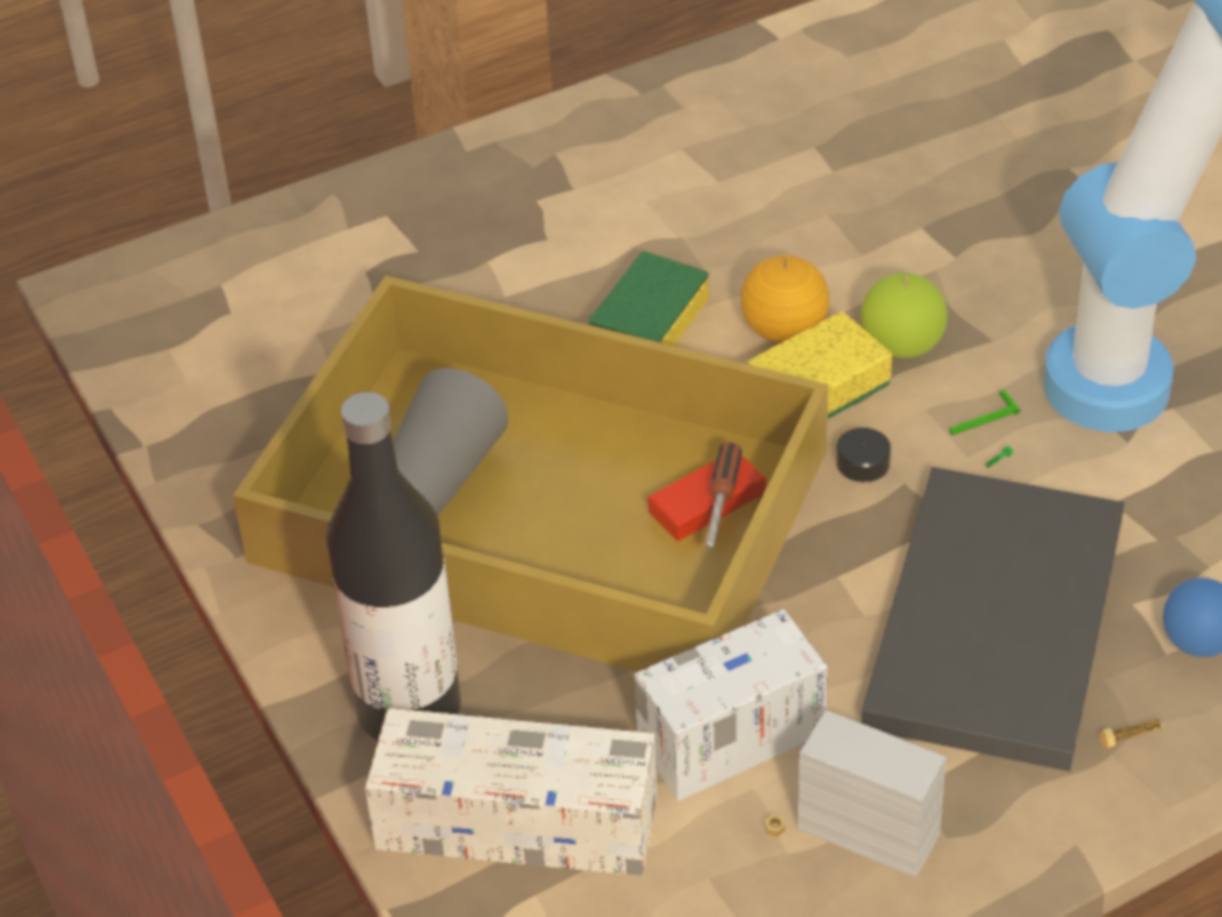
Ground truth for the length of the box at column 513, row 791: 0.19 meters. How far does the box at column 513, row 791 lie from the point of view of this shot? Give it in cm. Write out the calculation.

Real size ≈ 19.0 cm, as given
Edge pixels: (368, 777), (654, 805)
Size in the image = √((654 - 368)² + (805 - 777)²) = 287 px
Focal length ≈ 2510 px
Distance = focal length × real size / size in the image = 2510 × 19.0 / 287 = 166.2 cm
